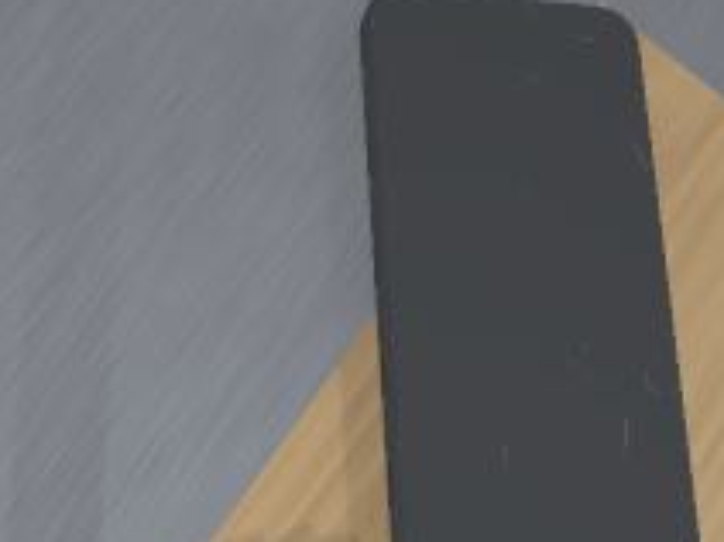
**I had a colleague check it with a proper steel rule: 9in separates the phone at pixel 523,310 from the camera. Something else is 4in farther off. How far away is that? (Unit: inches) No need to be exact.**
13in.

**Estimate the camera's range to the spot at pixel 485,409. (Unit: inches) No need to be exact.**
Approximately 9in.

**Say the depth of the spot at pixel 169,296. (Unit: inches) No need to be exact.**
Approximately 9in.

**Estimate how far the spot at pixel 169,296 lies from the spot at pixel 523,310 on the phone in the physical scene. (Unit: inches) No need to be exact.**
Approximately 3in.

